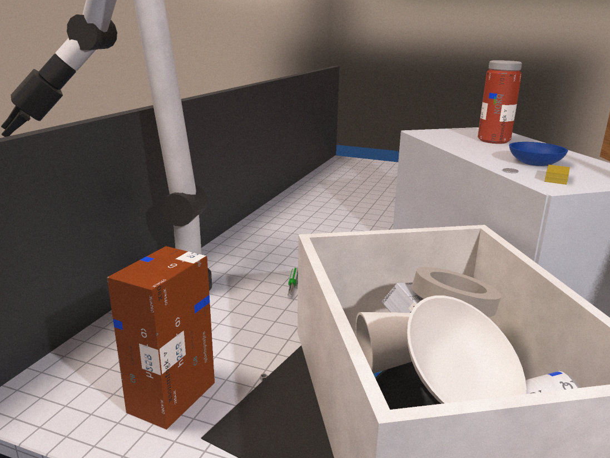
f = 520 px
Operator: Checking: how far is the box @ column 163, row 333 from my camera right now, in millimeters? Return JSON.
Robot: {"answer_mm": 600}
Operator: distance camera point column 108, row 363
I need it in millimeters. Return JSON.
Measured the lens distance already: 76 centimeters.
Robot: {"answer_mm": 760}
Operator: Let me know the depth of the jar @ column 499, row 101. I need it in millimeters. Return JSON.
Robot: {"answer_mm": 970}
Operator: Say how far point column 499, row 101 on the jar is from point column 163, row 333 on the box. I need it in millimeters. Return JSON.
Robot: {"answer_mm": 733}
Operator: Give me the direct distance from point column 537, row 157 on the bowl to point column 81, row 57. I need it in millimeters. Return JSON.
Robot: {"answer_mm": 787}
